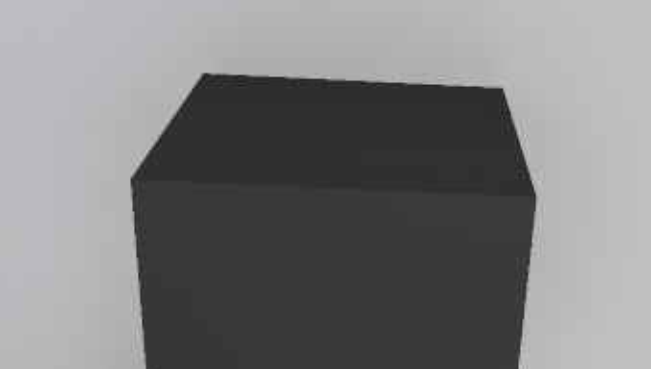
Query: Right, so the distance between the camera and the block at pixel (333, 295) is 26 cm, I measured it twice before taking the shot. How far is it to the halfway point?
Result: 13 cm
